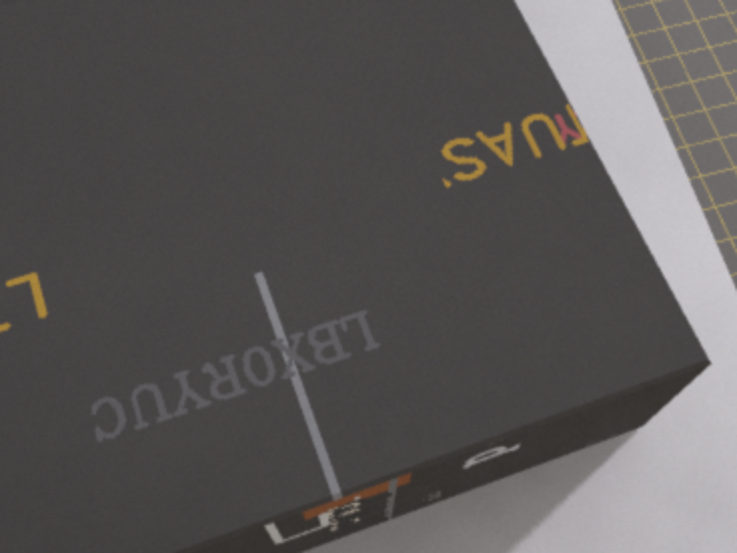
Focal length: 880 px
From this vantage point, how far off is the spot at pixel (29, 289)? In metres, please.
0.148 metres.
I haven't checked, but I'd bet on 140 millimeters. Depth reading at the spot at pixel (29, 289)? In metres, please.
0.148 metres.
